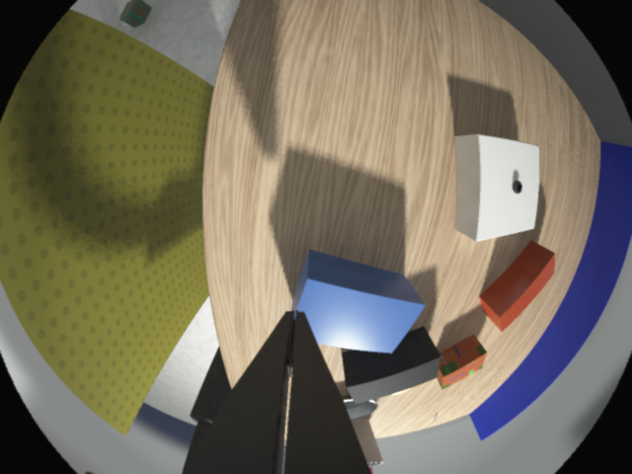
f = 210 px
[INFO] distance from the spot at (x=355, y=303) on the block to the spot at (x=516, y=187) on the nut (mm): 162
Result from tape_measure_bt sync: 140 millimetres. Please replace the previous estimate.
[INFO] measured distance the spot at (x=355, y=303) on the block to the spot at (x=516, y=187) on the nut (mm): 140
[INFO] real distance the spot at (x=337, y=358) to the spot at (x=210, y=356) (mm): 1660
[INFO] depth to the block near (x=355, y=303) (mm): 113
